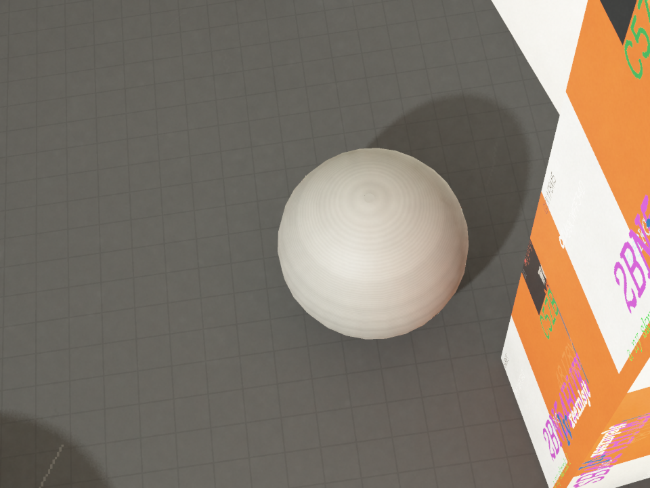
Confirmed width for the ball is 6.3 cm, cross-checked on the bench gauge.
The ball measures 6.3 cm across.
